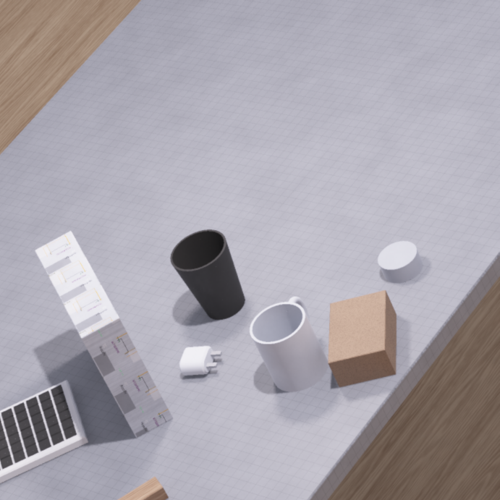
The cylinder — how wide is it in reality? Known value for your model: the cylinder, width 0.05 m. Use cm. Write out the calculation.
Physical size: about 5.0 cm, as given
Answer: 5.0 cm
